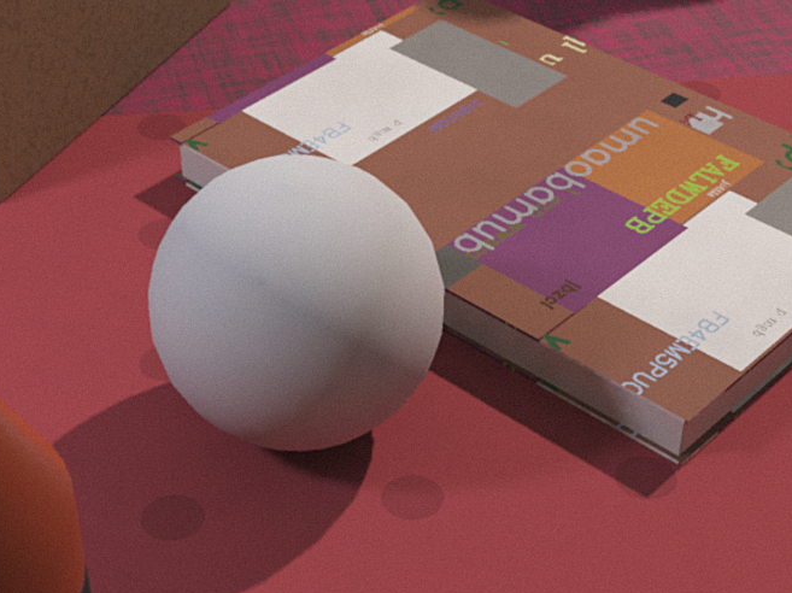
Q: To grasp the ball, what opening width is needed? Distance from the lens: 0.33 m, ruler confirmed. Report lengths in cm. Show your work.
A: Distance from the camera ≈ 33.0 cm (as stated)
Edge pixels: (148, 302), (443, 302)
Apparent size = 443 - 148 = 295 px
Focal length ≈ 1710 px
True size = distance from the camera × apparent size / focal length = 33.0 × 295 / 1710 = 5.7 cm
